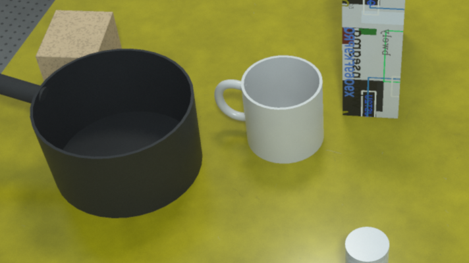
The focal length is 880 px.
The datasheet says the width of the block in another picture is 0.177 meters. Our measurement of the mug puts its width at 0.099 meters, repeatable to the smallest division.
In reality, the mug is 0.099 meters wide.
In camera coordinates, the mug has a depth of 0.951 meters.
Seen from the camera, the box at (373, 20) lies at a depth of 0.938 meters.
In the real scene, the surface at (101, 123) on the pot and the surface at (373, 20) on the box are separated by 0.347 meters, point to point.
